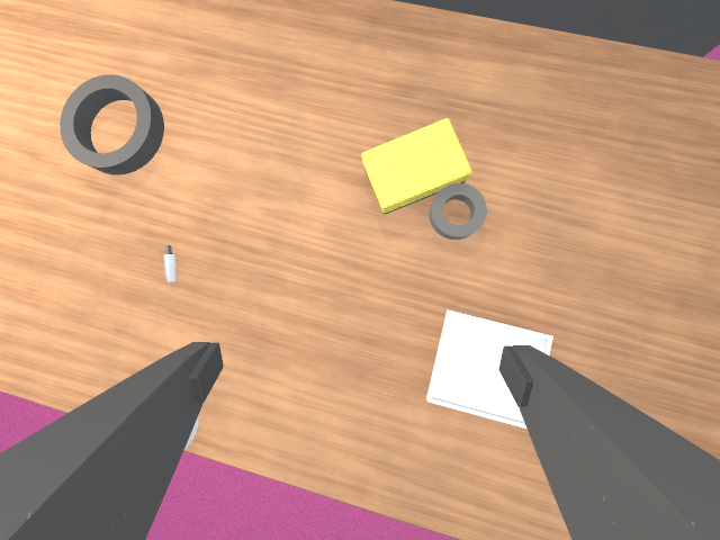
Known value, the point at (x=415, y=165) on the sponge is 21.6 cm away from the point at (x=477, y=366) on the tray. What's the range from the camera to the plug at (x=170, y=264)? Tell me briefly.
The depth of the plug at (x=170, y=264) is 39.6 cm.
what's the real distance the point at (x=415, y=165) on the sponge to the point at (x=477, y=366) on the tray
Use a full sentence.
The straight-line distance between the point at (x=415, y=165) on the sponge and the point at (x=477, y=366) on the tray is 21.6 cm.
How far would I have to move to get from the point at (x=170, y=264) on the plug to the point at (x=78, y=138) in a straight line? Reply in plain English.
Straight-line distance, the point at (x=170, y=264) on the plug to the point at (x=78, y=138): 18 cm.
